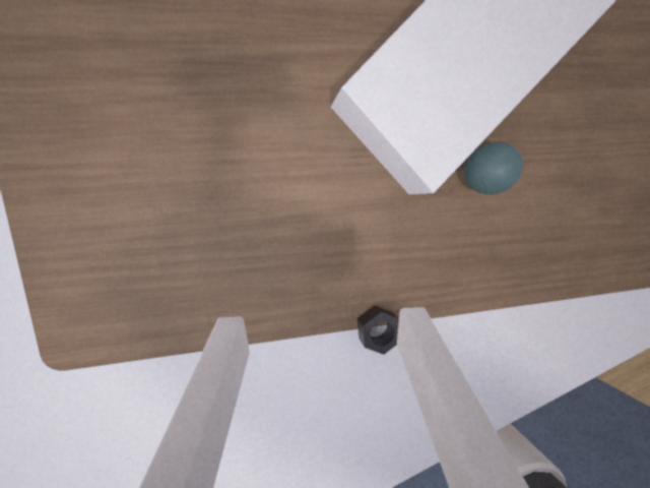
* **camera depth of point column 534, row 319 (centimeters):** 28
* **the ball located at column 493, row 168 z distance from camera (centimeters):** 21
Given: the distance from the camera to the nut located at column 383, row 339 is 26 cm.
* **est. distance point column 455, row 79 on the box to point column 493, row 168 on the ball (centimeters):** 7
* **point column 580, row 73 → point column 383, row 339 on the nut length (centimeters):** 31
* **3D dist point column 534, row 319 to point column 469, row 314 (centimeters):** 8
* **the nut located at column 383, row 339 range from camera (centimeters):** 26
